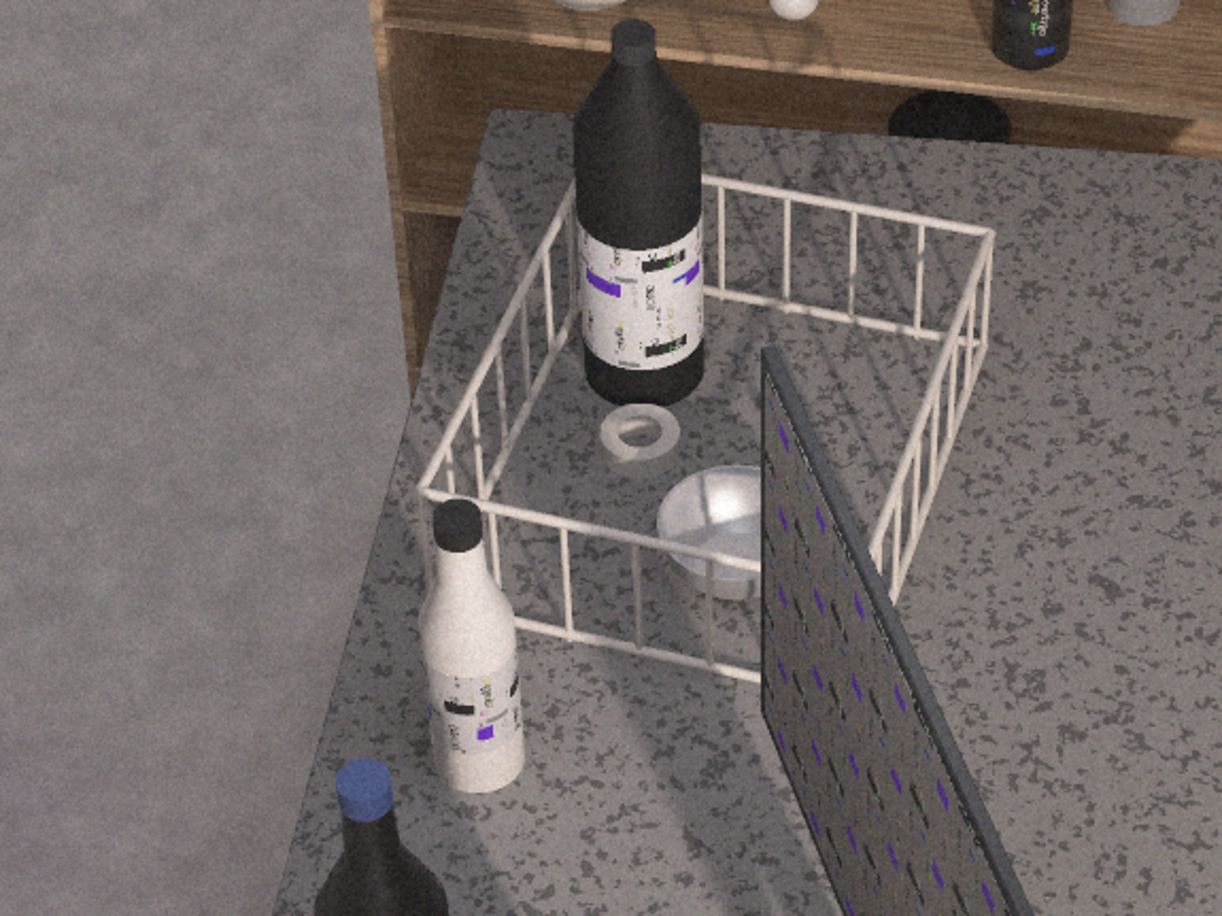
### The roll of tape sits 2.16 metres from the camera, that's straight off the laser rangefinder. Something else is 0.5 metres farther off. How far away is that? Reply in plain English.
That would be 2.66 metres.

